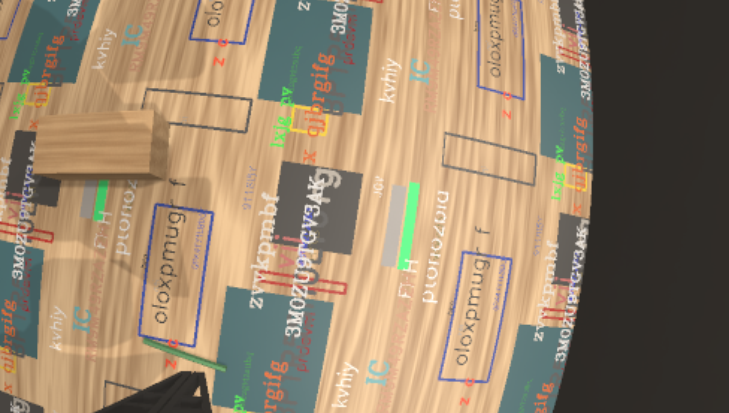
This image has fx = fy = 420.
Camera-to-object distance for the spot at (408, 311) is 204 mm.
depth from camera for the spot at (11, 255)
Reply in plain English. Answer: The depth is 168 mm.
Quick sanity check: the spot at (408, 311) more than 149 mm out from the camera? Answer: yes
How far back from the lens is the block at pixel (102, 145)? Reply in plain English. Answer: The camera is 158 mm from the block at pixel (102, 145).
